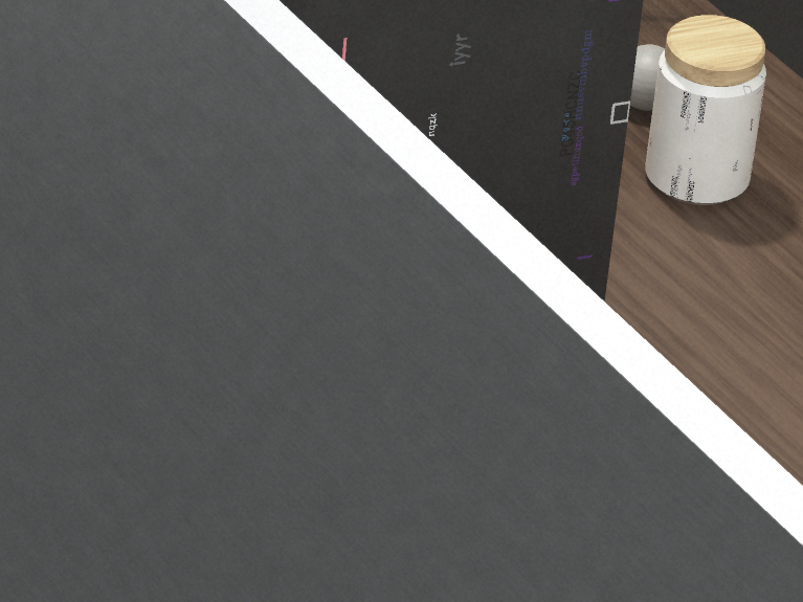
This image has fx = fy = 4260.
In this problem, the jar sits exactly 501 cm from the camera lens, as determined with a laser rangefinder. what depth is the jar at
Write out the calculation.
Distance = 501.0 cm (given)
No estimate is needed, so the answer is 501.0 cm.
